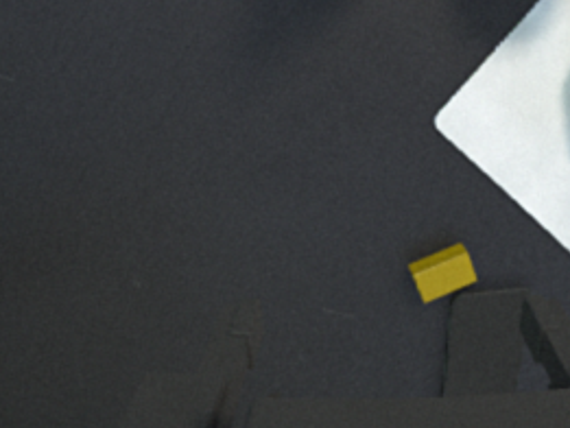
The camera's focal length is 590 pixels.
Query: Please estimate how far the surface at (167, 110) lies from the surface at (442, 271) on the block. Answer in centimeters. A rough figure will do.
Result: about 23 centimetres
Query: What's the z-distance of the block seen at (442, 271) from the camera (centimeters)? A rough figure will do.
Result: about 43 centimetres
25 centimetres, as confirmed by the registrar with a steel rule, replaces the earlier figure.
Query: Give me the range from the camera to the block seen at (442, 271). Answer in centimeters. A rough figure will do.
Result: 25 centimetres
